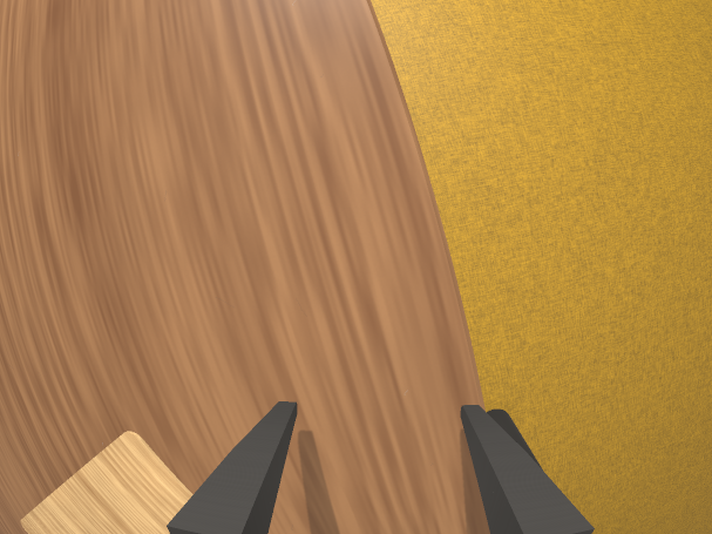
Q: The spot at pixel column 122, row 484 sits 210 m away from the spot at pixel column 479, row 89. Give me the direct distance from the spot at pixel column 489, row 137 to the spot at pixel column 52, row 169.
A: about 0.845 m
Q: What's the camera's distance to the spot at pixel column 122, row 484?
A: about 0.175 m
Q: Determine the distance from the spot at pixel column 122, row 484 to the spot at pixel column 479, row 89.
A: About 0.934 m, going by the photo. Is 210 m a typo?
